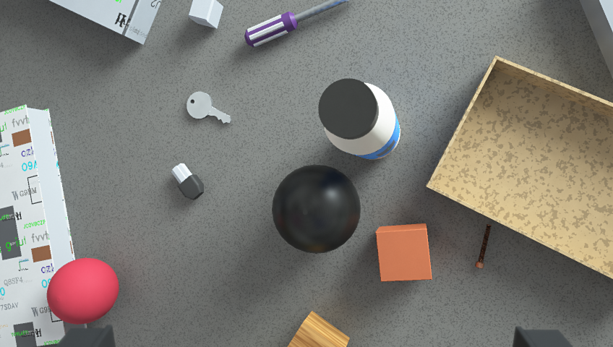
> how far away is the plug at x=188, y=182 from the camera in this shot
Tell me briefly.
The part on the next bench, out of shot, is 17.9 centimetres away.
About 37.9 centimetres.
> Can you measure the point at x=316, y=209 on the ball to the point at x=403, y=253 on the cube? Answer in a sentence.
My estimate is 7.2 centimetres.
